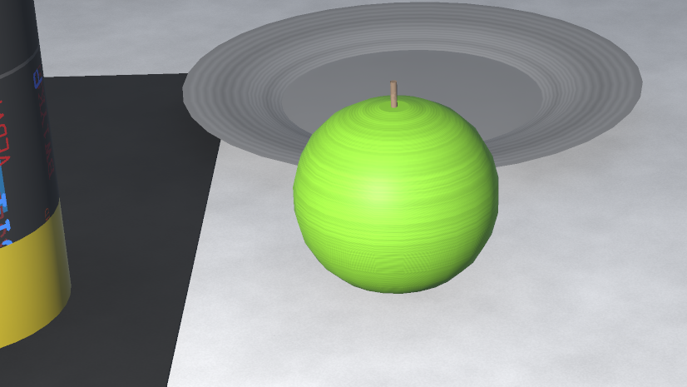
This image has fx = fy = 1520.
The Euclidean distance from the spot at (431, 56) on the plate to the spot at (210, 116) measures 0.145 meters.
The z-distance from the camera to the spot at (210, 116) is 0.725 meters.
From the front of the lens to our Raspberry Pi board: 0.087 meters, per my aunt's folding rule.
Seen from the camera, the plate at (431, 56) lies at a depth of 0.812 meters.
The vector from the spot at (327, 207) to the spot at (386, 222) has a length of 0.024 meters.
